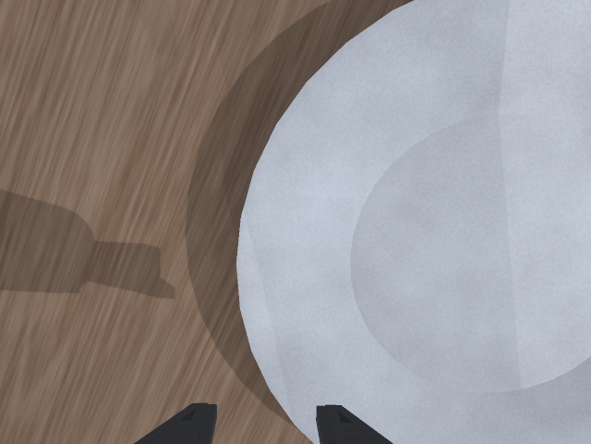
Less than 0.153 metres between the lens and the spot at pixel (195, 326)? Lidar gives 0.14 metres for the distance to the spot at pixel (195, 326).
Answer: Yes
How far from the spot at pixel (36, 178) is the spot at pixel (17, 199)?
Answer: About 0.01 metres
